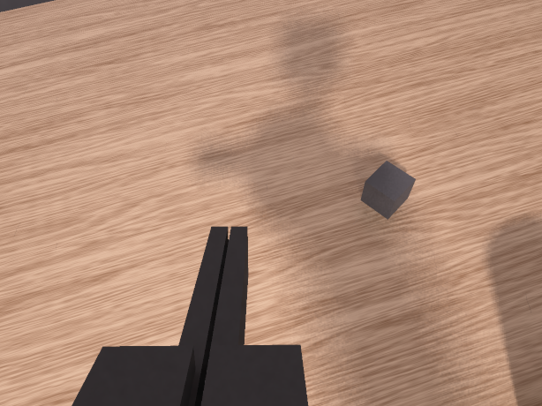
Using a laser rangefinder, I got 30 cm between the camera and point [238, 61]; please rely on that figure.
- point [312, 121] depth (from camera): 26 cm
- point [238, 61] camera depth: 30 cm
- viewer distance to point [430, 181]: 23 cm
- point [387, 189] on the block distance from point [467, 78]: 13 cm
